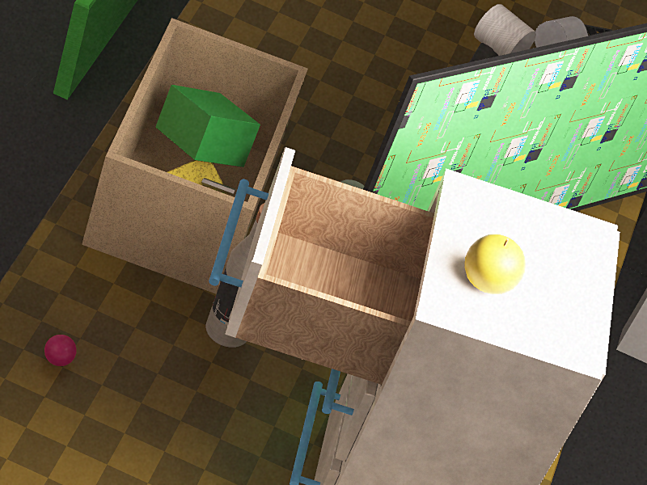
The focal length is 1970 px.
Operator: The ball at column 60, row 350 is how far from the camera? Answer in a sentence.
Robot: That's 245 cm.
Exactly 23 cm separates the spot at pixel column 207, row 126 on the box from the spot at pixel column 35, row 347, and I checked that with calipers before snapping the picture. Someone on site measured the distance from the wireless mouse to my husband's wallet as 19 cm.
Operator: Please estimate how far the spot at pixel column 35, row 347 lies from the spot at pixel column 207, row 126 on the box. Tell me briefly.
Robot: From what you told me, 23 cm.
